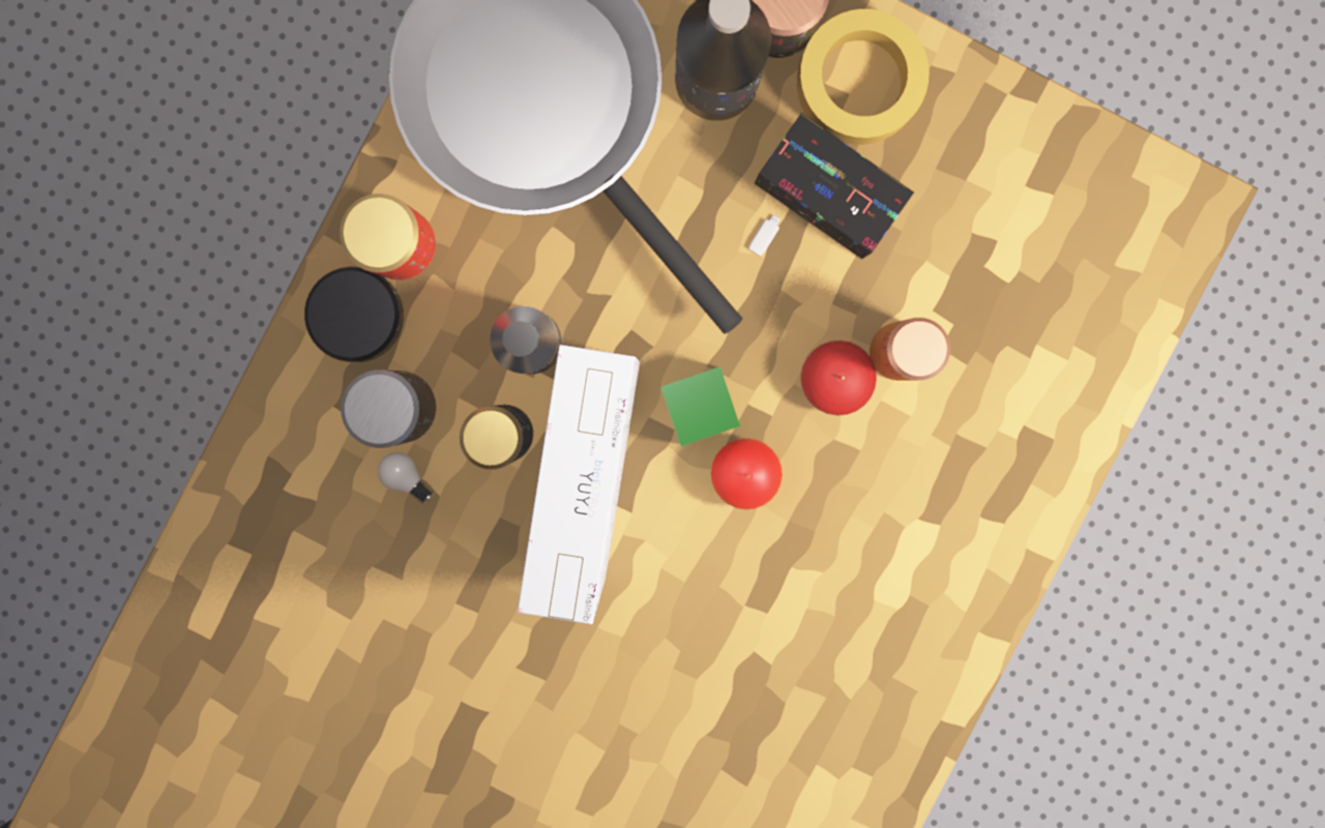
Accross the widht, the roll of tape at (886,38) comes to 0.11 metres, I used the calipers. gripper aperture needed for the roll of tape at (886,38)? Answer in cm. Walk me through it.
Actual size ≈ 11.0 cm (from the question)
There's nothing to calculate: the width is 11.0 cm.
